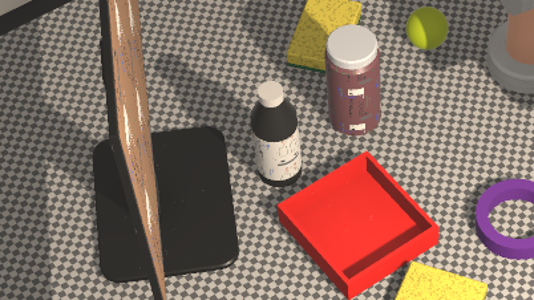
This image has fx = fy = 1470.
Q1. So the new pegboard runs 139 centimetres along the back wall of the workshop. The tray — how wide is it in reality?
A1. 15 centimetres

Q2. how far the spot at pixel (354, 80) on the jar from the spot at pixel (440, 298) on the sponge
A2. 29 centimetres

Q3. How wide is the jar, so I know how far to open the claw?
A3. 6 centimetres

